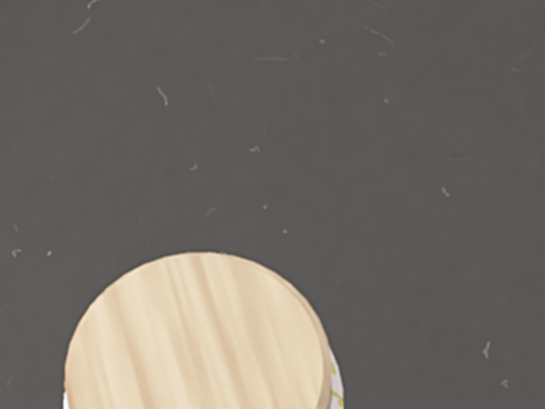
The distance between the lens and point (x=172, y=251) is 0.597 m.
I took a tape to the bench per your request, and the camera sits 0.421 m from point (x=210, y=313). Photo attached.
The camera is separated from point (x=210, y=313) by 0.421 m.
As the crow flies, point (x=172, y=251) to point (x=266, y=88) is 0.066 m.
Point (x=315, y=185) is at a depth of 0.606 m.
